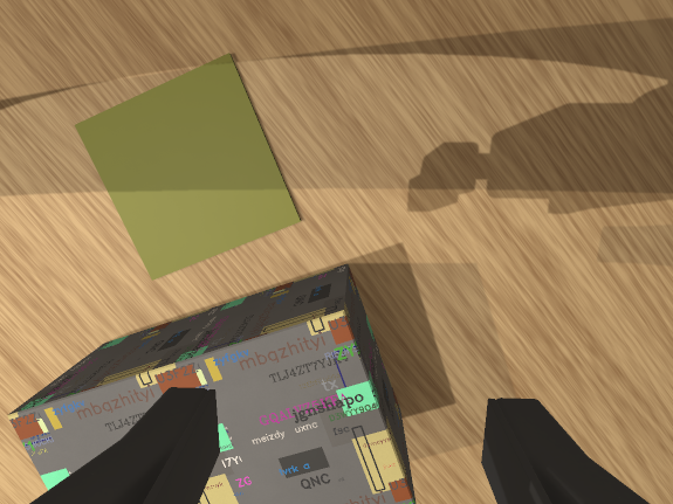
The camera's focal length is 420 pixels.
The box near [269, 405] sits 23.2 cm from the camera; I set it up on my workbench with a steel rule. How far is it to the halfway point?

11.6 cm

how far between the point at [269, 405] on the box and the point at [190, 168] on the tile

17.1 cm

